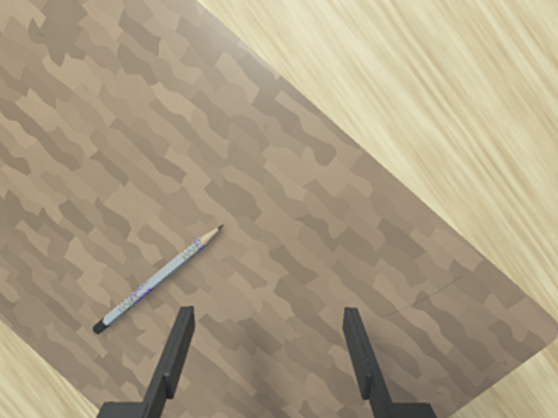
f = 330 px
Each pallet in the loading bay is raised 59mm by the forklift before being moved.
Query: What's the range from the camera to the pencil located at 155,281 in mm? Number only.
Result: 210
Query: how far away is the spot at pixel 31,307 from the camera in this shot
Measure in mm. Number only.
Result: 240
